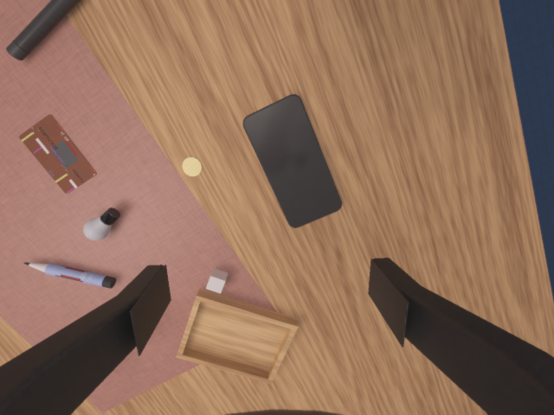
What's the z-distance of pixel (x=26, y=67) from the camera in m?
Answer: ~0.306 metres
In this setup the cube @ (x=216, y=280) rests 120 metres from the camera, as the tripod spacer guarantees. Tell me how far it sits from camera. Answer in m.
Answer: That 120 metres doesn't fit this picture. I'd estimate 0.368 metres.
